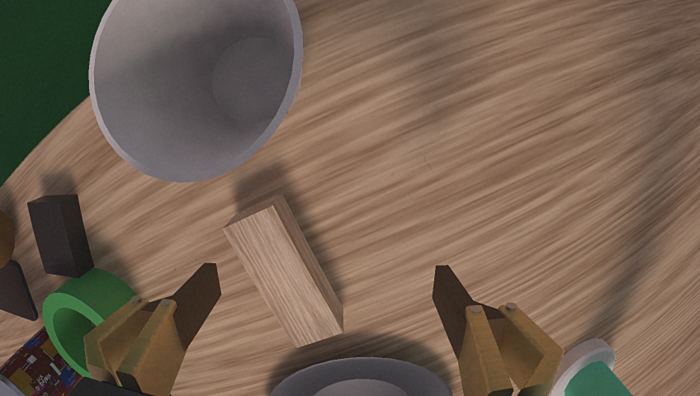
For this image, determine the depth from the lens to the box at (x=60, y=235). 20.1 cm.
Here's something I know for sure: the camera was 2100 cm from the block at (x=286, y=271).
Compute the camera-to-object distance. It looks closer to 20.5 cm, so I'd double-check that 2100 cm.
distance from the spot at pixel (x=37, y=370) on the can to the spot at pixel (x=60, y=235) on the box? 13.9 cm.
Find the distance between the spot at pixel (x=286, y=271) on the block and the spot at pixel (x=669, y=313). 47 cm.
